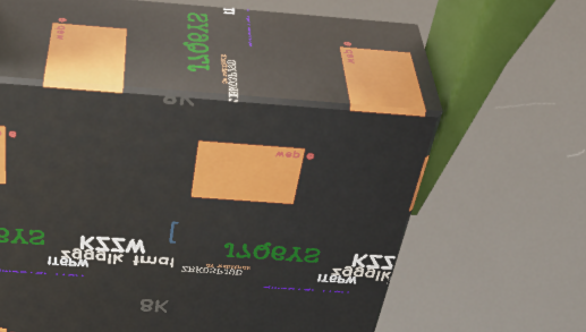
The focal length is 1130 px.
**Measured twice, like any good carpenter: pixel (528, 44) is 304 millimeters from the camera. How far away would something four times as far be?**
1216 millimeters

